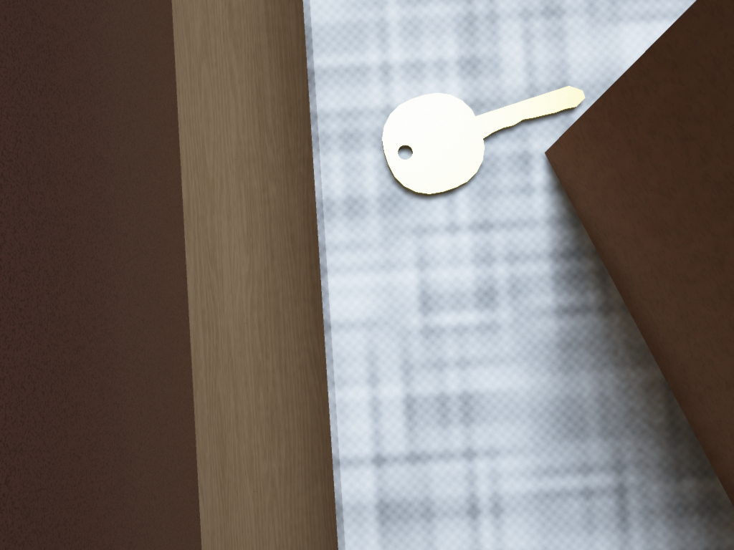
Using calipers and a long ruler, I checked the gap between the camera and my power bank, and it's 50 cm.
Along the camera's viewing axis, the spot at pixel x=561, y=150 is 21 cm out.
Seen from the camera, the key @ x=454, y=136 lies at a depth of 22 cm.
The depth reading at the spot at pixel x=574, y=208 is 22 cm.
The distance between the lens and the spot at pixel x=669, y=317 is 19 cm.
